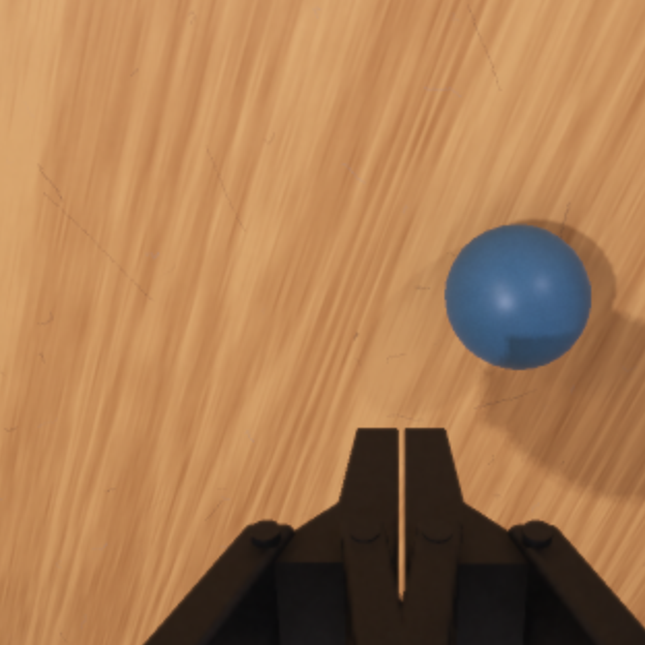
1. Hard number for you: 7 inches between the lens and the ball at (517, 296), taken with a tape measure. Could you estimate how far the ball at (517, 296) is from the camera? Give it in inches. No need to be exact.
7 inches
